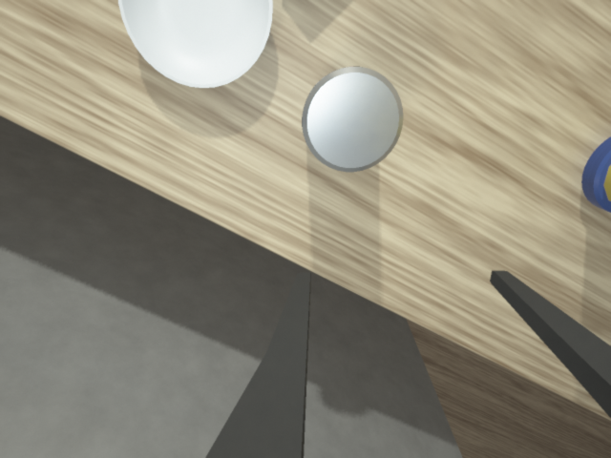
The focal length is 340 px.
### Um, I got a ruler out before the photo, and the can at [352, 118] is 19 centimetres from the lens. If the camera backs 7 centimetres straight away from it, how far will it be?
26 centimetres

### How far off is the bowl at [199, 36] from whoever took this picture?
24.8 centimetres

